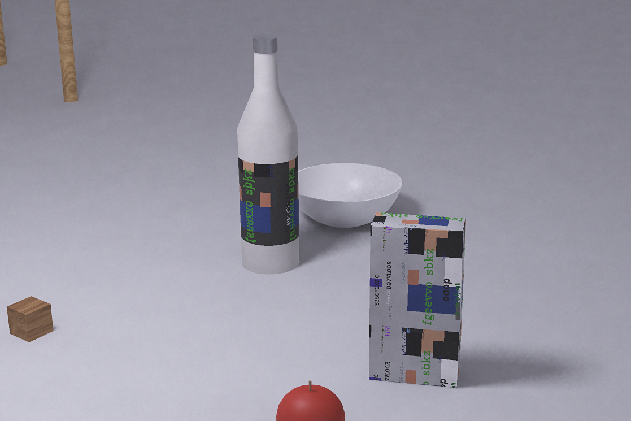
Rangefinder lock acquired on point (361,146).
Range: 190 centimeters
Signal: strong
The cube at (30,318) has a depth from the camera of 123.8 centimeters.
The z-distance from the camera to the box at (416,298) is 111.3 centimeters.
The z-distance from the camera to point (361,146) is 190 centimeters.
